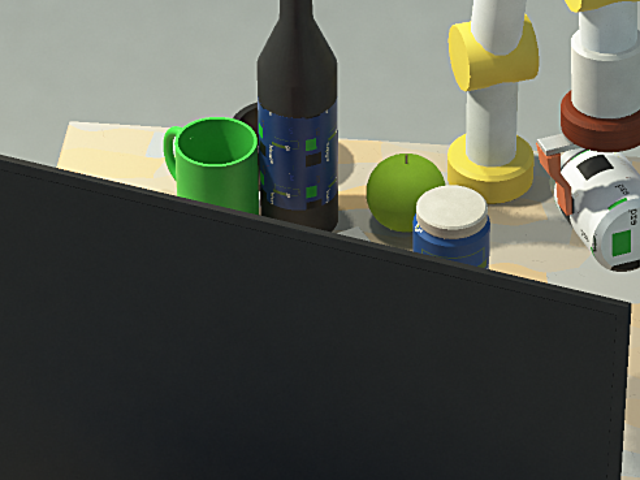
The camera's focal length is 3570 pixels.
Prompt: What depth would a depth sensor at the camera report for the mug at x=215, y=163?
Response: 3.49 meters

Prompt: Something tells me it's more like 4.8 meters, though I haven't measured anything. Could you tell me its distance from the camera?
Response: 3.49 meters

